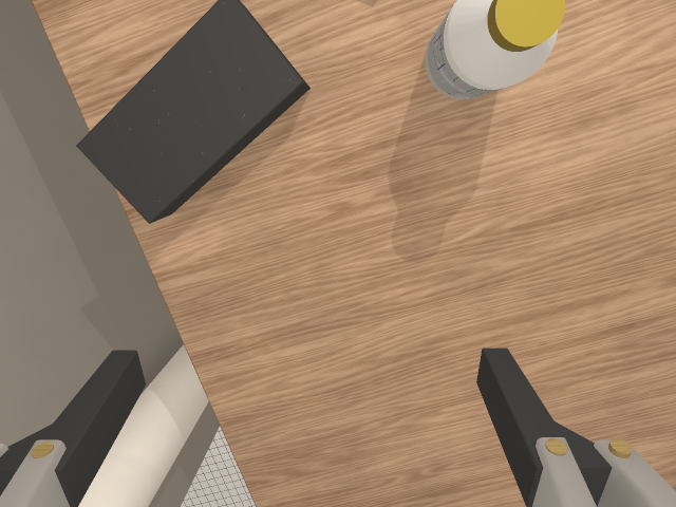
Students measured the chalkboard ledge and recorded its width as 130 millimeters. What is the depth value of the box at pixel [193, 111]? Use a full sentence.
The distance between the lens and the box at pixel [193, 111] is 300 millimeters.
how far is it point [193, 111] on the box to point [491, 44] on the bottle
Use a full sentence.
The 3D distance between point [193, 111] on the box and point [491, 44] on the bottle comes to 191 millimeters.
